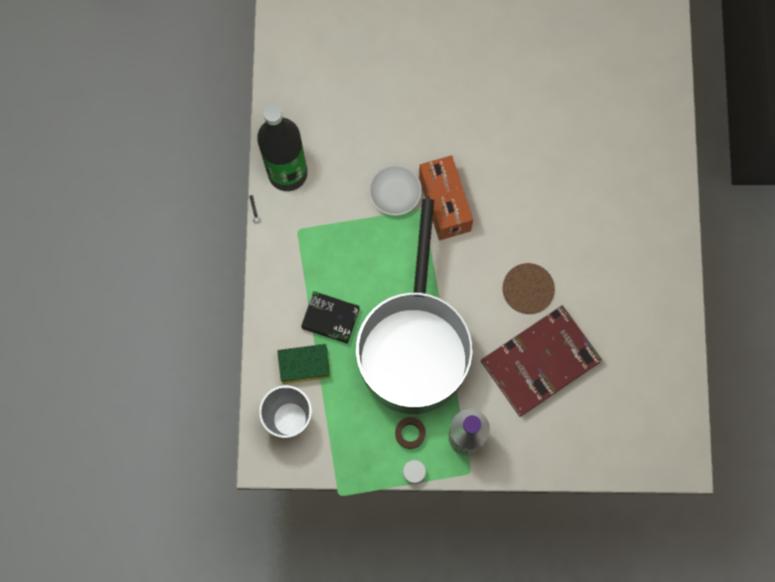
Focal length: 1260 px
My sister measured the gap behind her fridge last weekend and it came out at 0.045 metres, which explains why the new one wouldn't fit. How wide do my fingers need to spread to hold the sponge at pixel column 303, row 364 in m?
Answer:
Around 0.06 metres.
